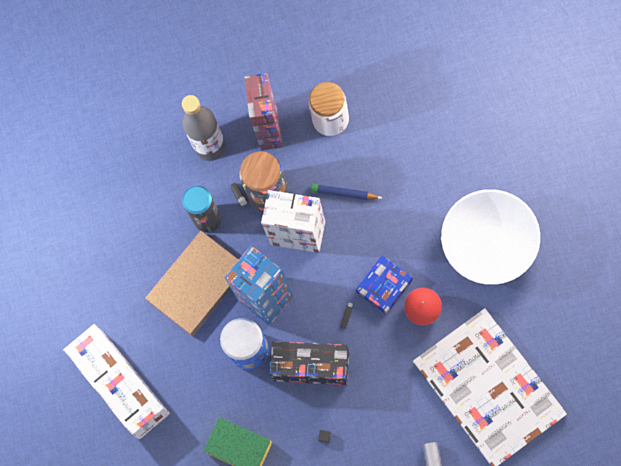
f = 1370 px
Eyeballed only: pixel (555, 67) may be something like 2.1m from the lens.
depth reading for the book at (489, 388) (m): 2.4
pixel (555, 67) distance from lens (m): 2.6
